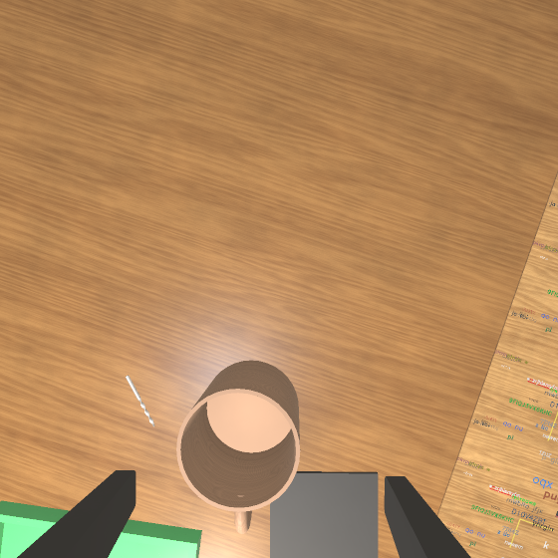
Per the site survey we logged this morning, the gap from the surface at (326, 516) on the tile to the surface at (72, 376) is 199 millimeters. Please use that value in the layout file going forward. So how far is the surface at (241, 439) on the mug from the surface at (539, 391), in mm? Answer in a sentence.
Measured in 3D, the distance from the surface at (241, 439) on the mug to the surface at (539, 391) is 768 millimeters.
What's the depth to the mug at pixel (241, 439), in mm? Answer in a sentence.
The mug at pixel (241, 439) is at a depth of 322 millimeters.
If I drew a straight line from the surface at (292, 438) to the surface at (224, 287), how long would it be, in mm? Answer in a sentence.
The vector from the surface at (292, 438) to the surface at (224, 287) has a length of 108 millimeters.
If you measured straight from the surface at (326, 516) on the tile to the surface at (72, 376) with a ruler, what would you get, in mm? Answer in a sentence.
Measured point to point, the surface at (326, 516) on the tile and the surface at (72, 376) are 199 millimeters apart.
